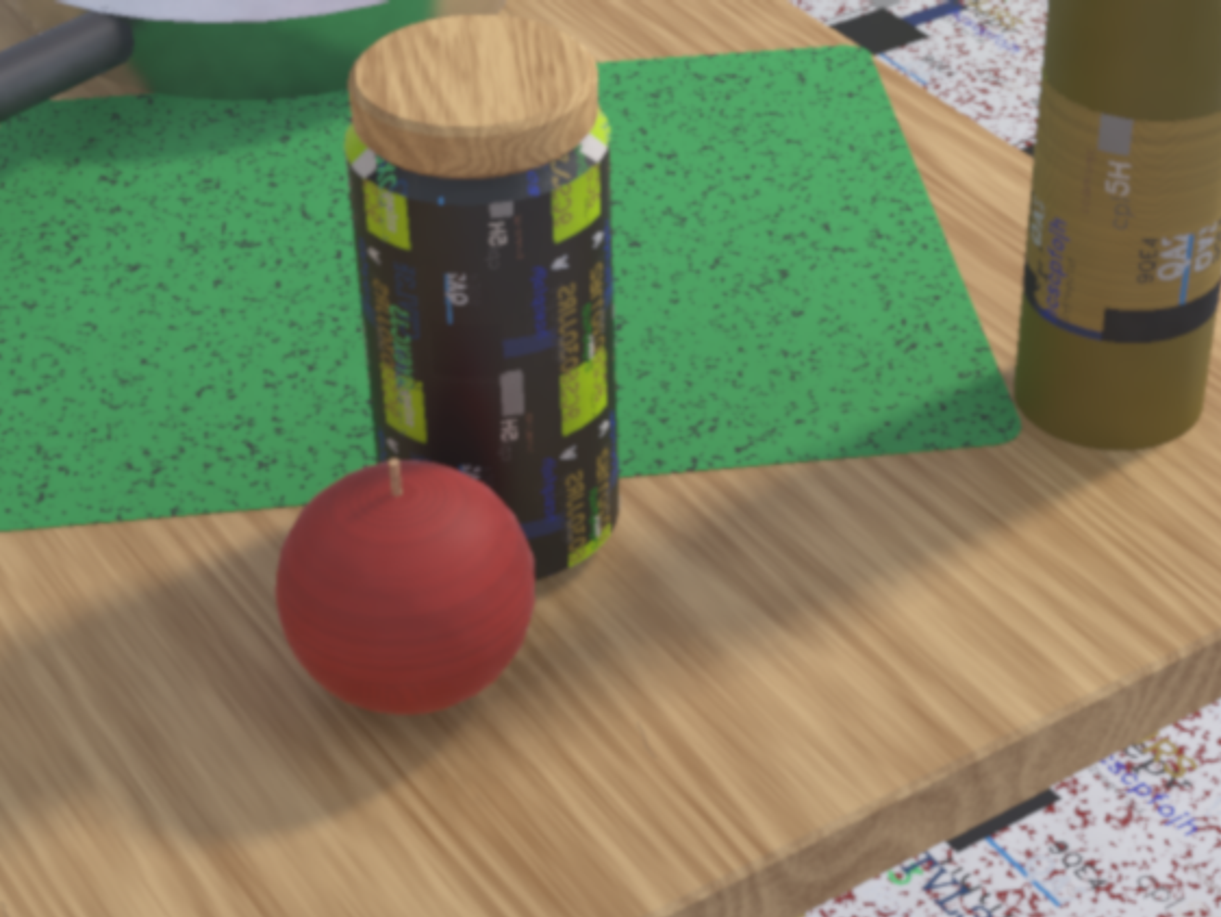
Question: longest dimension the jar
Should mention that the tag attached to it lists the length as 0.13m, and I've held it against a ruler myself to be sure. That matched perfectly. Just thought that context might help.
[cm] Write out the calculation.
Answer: True span = 13.0 cm (as stated)
No estimate is needed, so the answer is 13.0 cm.
